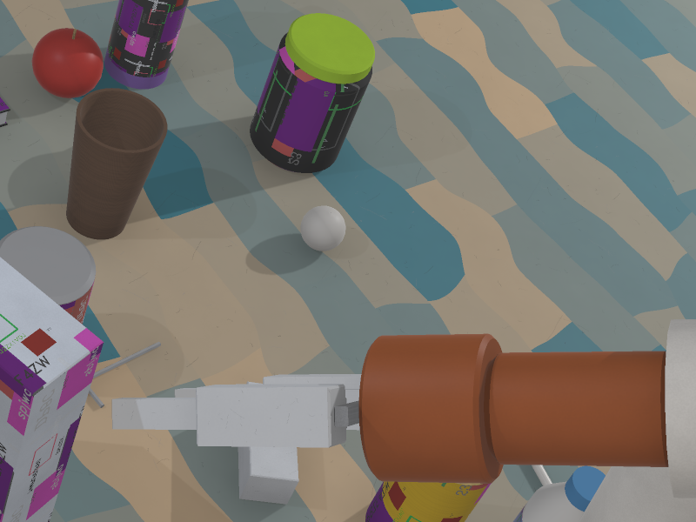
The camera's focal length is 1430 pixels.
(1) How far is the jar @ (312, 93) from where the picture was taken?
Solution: approx. 1248 millimeters
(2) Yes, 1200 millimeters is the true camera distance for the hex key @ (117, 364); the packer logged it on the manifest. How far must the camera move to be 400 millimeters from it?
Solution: 800 millimeters
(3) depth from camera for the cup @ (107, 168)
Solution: approx. 1212 millimeters
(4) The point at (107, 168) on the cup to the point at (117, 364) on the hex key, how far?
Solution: approx. 167 millimeters
